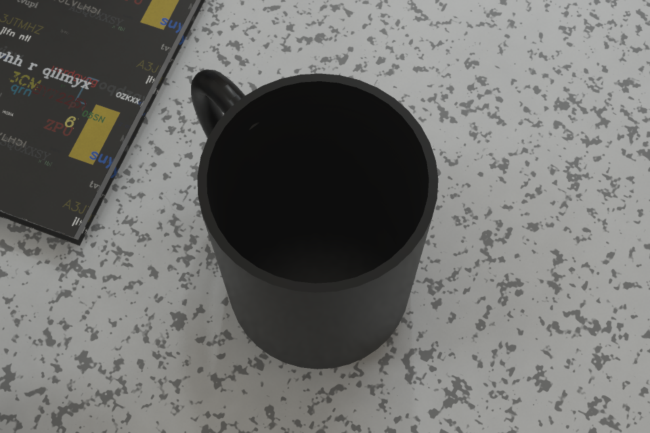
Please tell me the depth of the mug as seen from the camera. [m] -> 0.393m
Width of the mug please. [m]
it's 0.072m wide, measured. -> 0.072m
